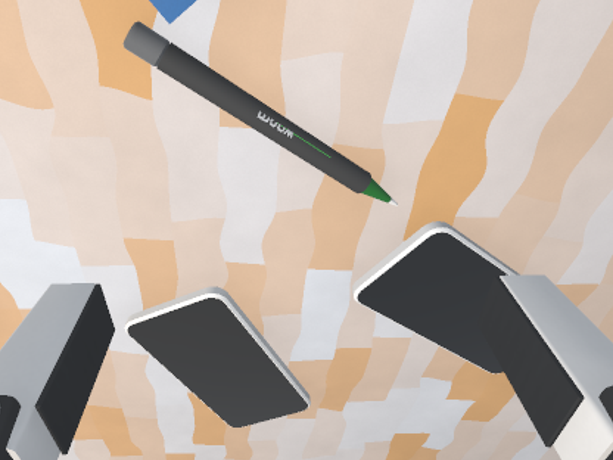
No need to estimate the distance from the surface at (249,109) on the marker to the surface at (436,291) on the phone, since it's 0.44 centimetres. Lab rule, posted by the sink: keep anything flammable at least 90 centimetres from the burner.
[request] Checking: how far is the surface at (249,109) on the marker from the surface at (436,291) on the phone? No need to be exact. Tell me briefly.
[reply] About 16 centimetres, going by the photo. Is 0.44 centimetres a typo?
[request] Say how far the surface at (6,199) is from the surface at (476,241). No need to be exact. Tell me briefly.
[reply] I get 25 centimetres.
